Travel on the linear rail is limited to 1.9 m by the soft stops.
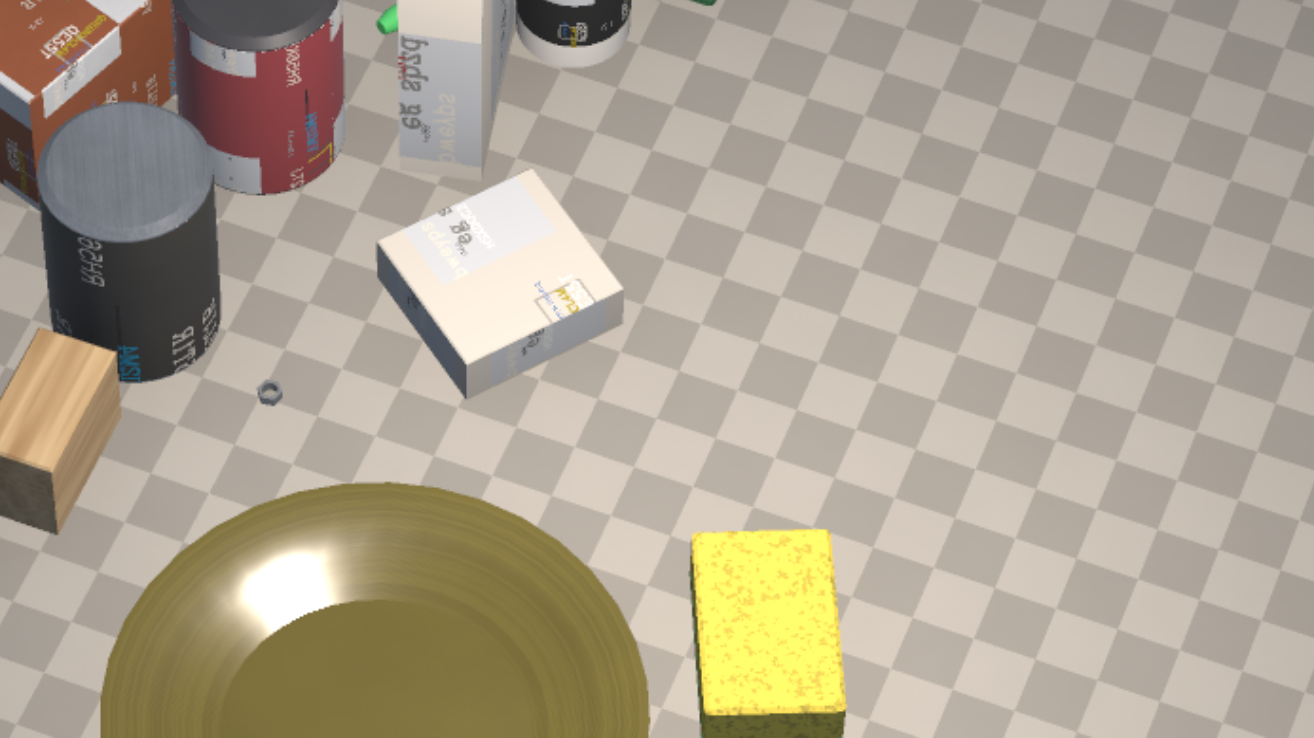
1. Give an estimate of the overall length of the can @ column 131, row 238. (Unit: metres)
About 0.13 m
